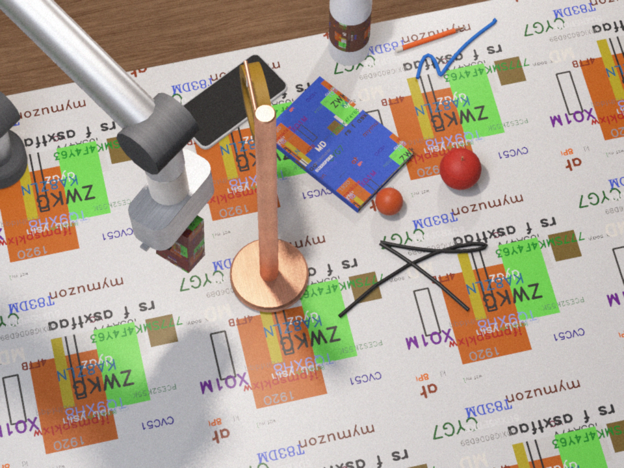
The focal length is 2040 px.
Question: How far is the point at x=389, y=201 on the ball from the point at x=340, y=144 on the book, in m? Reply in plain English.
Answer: ~0.12 metres

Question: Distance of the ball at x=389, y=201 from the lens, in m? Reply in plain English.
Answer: Somewhere near 2.86 metres.

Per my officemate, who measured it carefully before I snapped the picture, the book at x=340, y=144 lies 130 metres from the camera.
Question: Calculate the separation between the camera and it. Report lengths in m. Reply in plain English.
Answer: I think there's been a mix-up: it looks like 2.93 metres, not 130 metres.

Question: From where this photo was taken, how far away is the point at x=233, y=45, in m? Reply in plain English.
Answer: Its depth is about 3.71 metres.

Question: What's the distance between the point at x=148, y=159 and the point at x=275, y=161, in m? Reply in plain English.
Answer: Somewhere around 0.23 metres.

